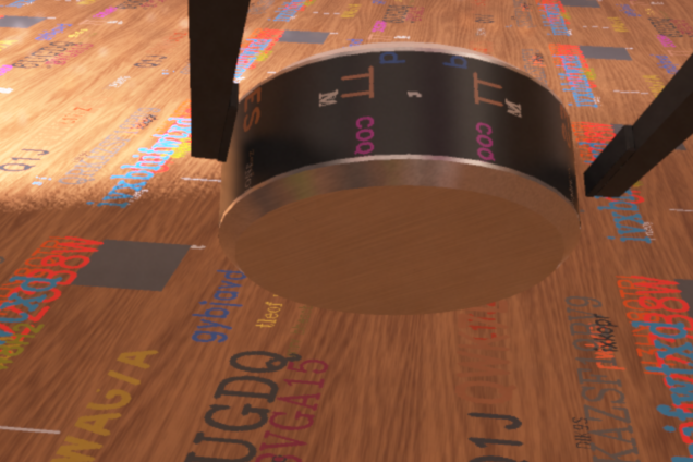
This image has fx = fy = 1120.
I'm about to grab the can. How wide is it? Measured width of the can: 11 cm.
11 cm
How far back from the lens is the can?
31.7 cm
